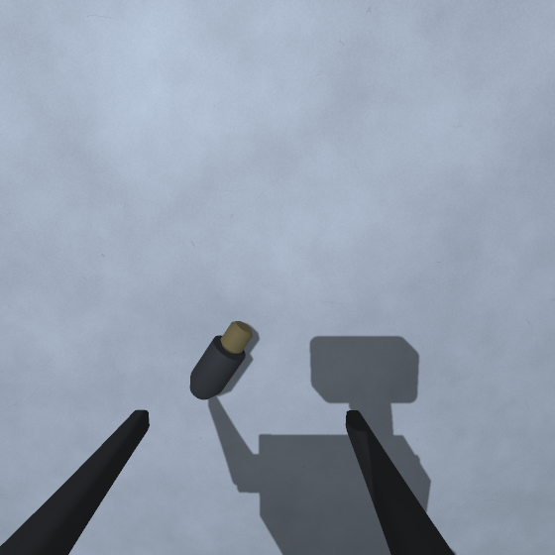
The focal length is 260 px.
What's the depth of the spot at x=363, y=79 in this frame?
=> Roughly 12 cm from the viewpoint.
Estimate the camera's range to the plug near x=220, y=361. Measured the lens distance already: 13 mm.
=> About 12.8 cm, going by the photo. Is 13 mm a typo?
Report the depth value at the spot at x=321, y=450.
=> It's roughly 16 cm from the lens.
